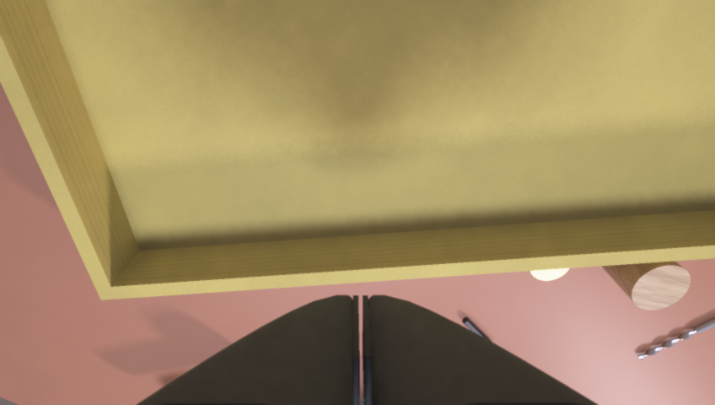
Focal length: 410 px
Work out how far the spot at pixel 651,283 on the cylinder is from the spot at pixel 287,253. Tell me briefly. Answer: Roughly 15.2 cm in a straight line.
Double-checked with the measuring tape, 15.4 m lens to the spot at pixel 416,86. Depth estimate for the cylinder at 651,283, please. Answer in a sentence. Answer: I'd estimate 17.2 cm.
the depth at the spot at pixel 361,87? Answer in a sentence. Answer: The depth is 15.4 cm.
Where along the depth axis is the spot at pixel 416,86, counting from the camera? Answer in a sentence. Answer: Roughly 15.4 cm. The 15.4 m figure must have the wrong number or unit.
